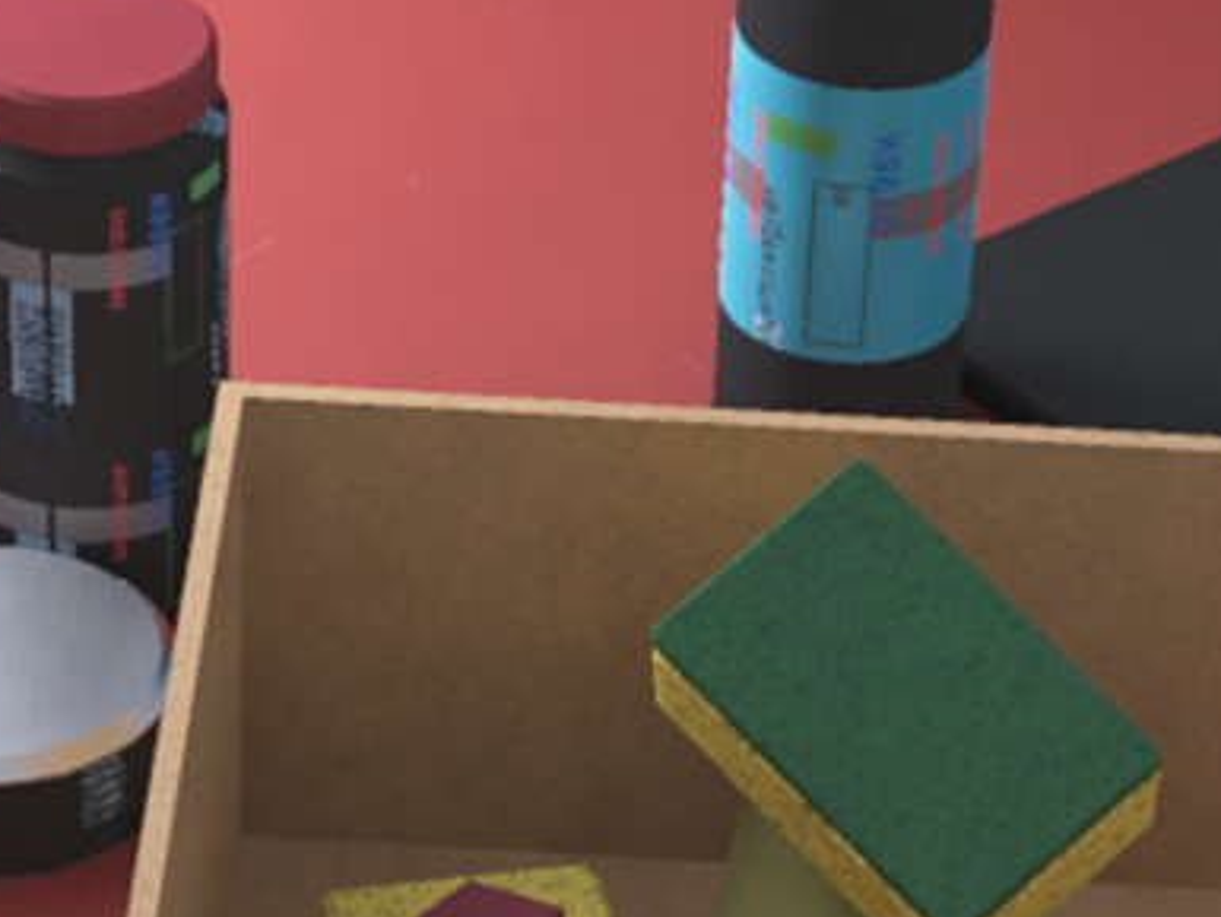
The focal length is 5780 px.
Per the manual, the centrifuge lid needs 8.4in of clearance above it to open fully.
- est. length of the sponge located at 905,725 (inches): 3.7
